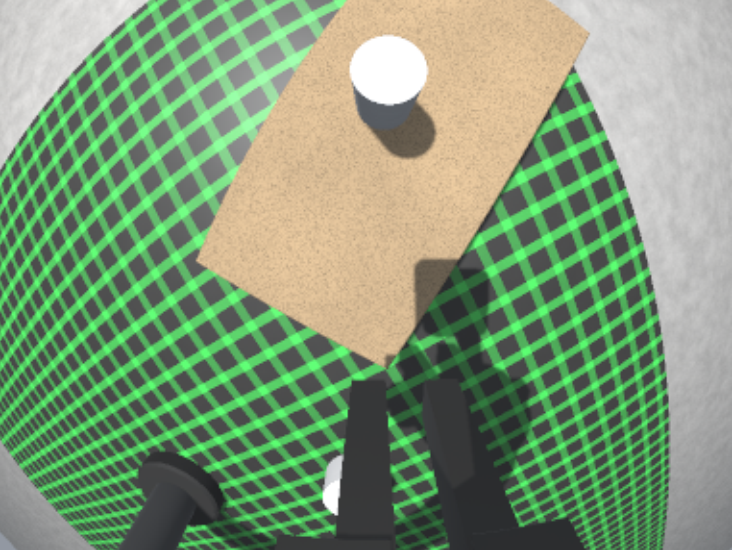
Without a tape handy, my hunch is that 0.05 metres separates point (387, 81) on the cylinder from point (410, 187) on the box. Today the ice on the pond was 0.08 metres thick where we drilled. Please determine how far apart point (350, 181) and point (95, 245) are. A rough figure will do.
0.22 metres
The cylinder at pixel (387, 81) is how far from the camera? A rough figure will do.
0.11 metres
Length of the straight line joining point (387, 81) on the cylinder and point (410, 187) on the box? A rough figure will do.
0.06 metres
